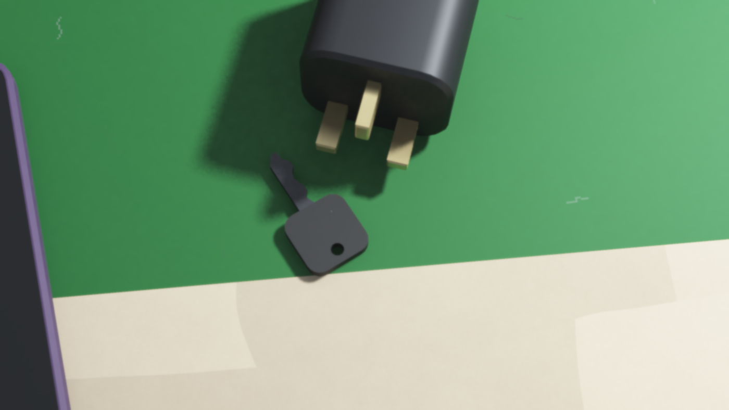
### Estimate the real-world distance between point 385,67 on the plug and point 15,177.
approx 11.6 centimeters

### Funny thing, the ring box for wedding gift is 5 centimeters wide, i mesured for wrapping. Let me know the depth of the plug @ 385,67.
Roughly 30.6 centimeters from the viewpoint.

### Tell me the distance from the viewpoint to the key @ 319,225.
Approximately 32.6 centimeters.

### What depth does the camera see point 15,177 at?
I'd estimate 32.5 centimeters.

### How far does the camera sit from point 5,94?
33.6 centimeters, roughly.

